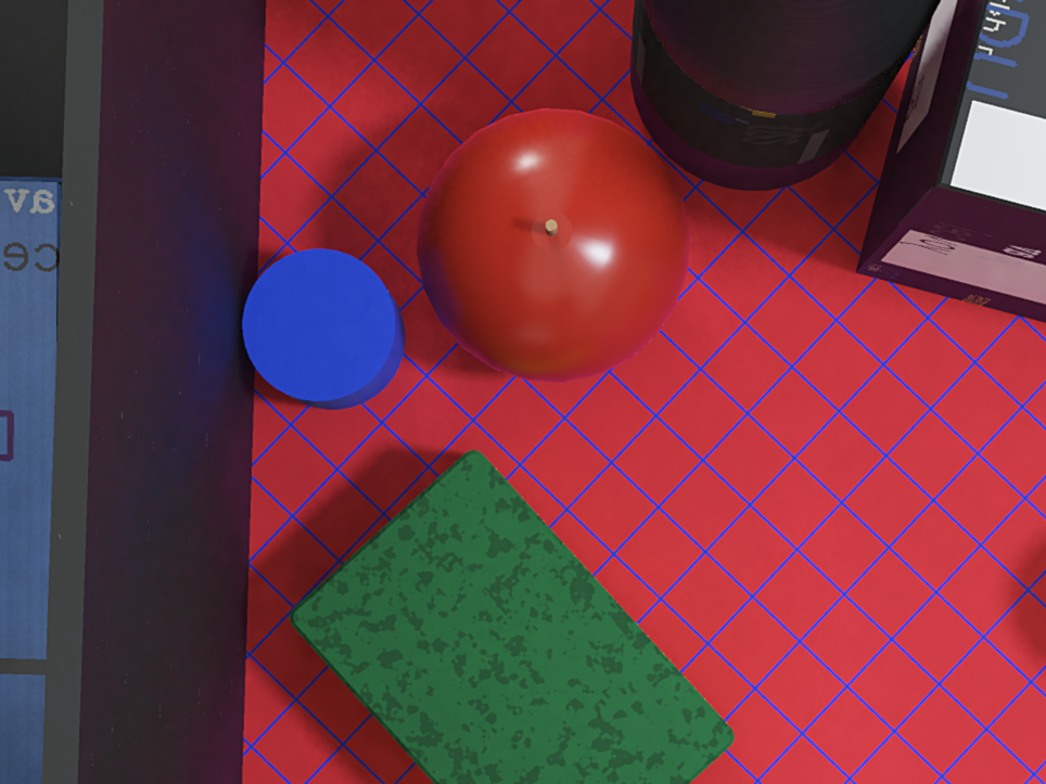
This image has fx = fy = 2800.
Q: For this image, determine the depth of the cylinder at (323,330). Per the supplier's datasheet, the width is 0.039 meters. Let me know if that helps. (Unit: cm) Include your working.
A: True size = 3.9 cm, as given
Edges: (265, 271), (382, 388)
Size in the image = sqrt((382 - 265)**2 + (388 - 271)**2) = 165 px
Distance = focal length * true size / size in the image = 2800 * 3.9 / 165 = 66.2 cm
